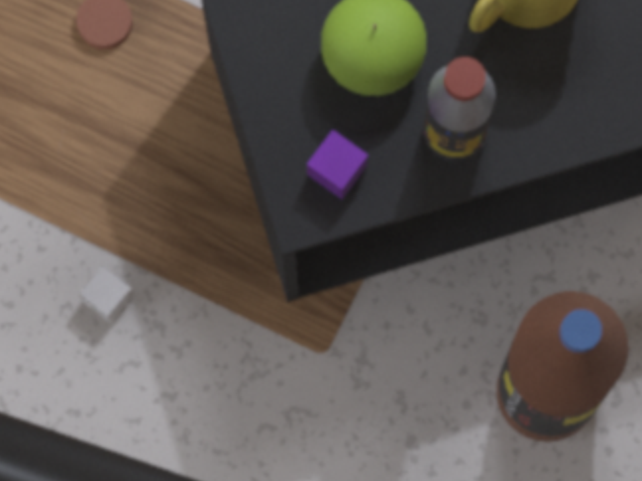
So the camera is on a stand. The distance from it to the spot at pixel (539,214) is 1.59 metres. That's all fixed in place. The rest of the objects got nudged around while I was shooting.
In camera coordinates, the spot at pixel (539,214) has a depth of 1.59 metres.
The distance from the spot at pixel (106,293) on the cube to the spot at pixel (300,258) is 0.12 metres.
